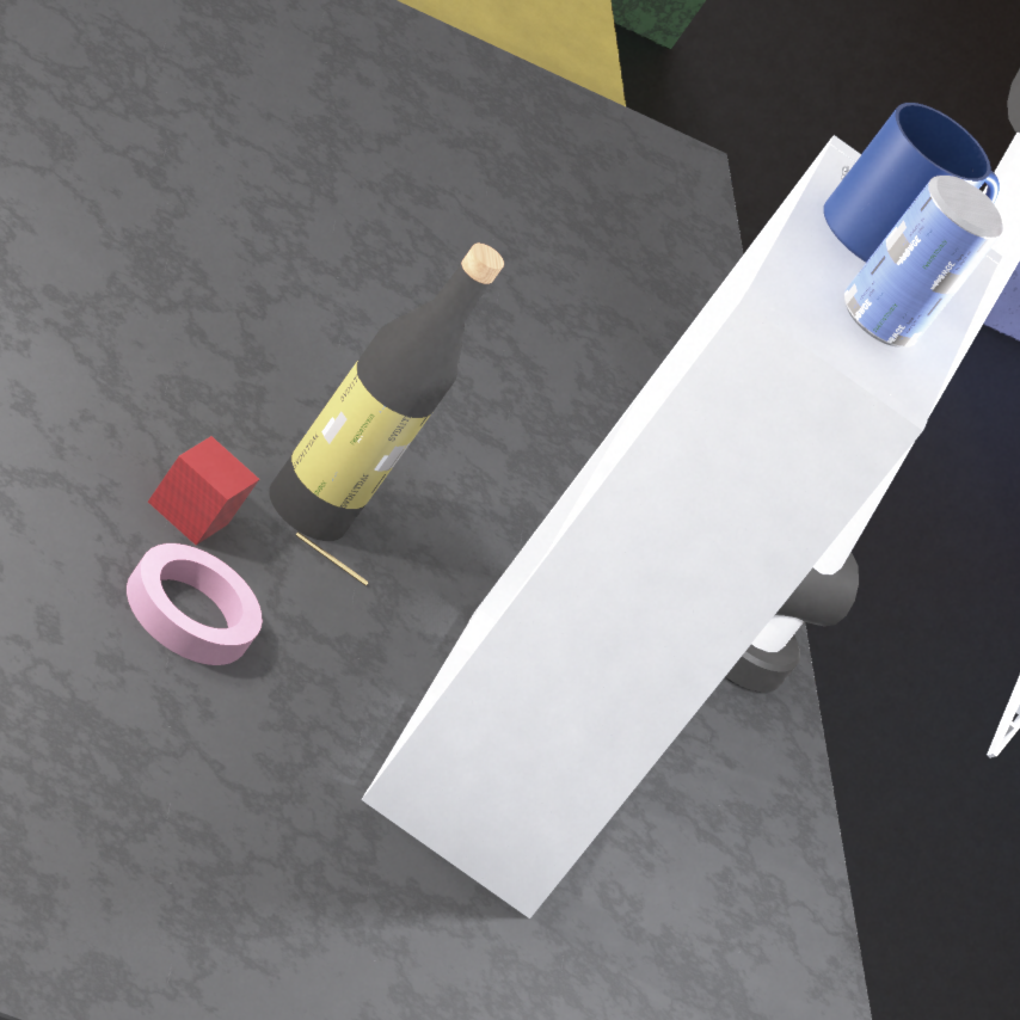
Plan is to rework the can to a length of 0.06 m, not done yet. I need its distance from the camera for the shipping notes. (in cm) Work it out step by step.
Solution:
Real size: about 13.3 cm
Endpoints: (868, 332), (979, 190)
Size in the image = sqrt((979 - 868)^2 + (332 - 190)^2) = 180 px
Focal length: about 4660 px
Depth = focal length * real size / size in the image = 4660 * 13.3 / 180 = 344.3 cm
